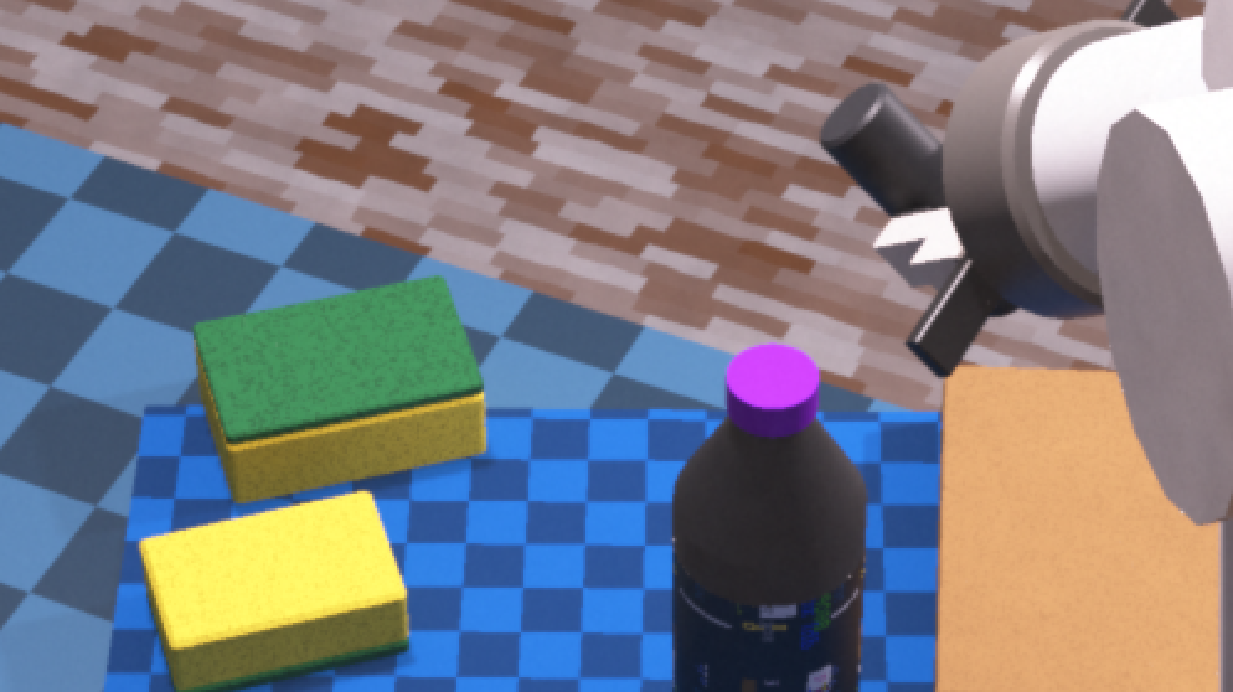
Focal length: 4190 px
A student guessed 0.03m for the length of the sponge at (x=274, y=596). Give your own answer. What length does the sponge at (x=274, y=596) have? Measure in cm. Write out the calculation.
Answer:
Distance: about 150.0 cm
Edge pixels: (155, 622), (395, 569)
Apparent size = sqrt((395 - 155)^2 + (622 - 569)^2) = 246 px
Actual size = distance * apparent size / focal length = 150.0 * 246 / 4190 = 8.8 cm
